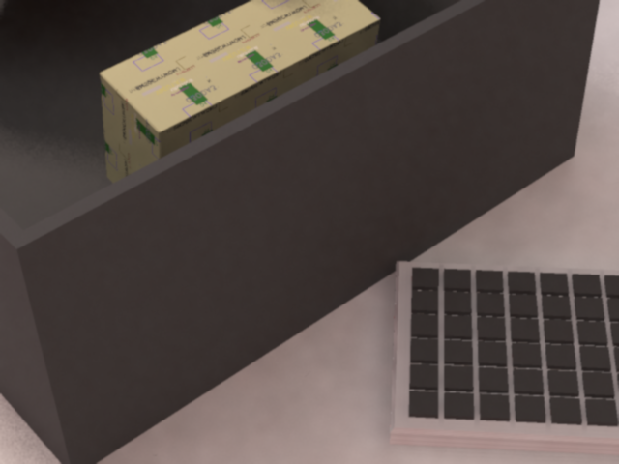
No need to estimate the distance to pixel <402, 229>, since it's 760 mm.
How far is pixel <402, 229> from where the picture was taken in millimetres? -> From what you told me, 760 mm.
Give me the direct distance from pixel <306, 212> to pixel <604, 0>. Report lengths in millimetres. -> I get 424 mm.
